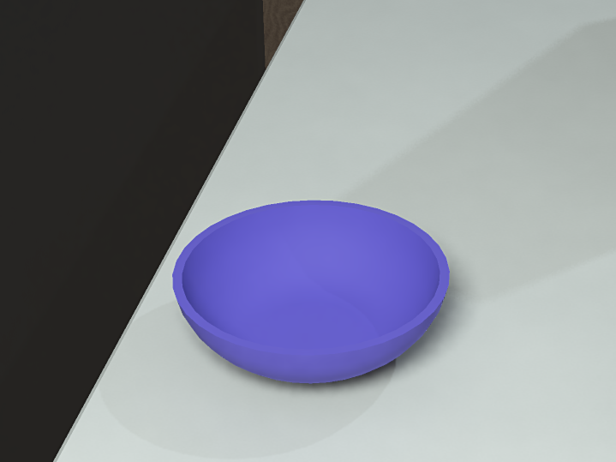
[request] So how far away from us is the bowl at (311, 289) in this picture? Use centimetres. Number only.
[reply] 58.5
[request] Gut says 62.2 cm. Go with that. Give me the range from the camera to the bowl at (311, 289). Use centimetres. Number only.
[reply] 58.5
